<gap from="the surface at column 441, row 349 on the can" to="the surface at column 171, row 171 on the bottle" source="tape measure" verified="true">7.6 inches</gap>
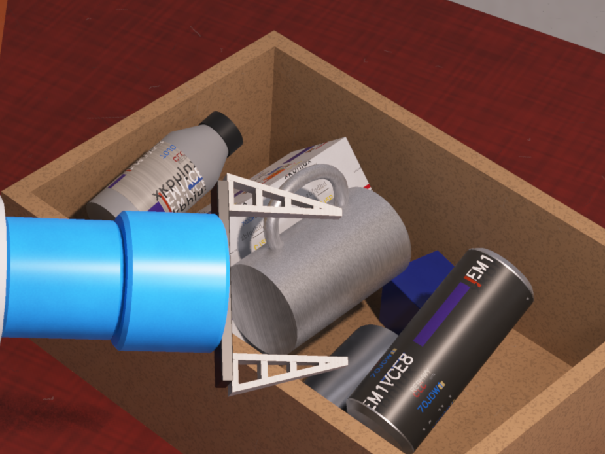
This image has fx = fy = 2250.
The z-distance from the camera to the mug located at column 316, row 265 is 48.3 inches.
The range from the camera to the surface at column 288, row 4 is 62.7 inches.
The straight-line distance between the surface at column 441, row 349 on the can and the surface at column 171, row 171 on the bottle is 7.6 inches.
